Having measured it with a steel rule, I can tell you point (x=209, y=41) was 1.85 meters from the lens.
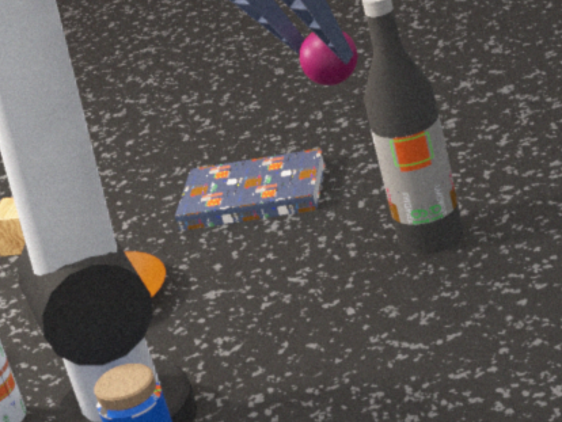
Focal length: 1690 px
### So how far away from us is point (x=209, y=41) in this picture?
It's 1.85 meters, as stated.

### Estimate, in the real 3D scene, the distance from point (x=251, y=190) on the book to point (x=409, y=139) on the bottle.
Straight line: 0.23 meters.

